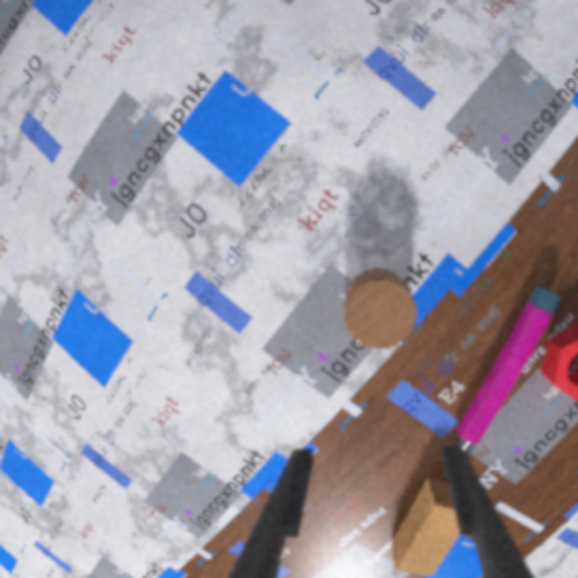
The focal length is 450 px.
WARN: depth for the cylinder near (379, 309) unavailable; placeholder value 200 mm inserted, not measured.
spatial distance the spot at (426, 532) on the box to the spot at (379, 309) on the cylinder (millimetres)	152
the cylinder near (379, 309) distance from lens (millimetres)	216
